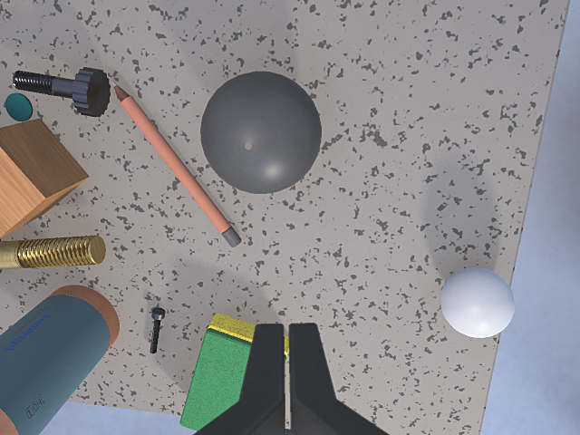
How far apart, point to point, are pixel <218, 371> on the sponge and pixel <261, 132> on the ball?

18.5 centimetres

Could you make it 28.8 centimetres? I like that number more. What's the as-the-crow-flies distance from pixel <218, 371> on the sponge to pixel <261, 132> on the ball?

18.5 centimetres

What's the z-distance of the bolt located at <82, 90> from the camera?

27.3 centimetres

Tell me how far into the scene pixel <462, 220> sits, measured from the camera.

29.8 centimetres

